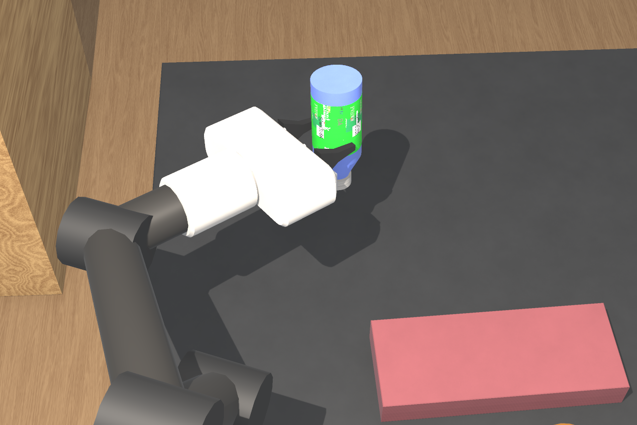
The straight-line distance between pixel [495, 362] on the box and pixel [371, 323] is 14 centimetres.
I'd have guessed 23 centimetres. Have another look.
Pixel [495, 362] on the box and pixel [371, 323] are 14 centimetres apart.
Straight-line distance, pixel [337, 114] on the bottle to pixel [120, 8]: 168 centimetres.
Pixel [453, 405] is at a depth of 100 centimetres.
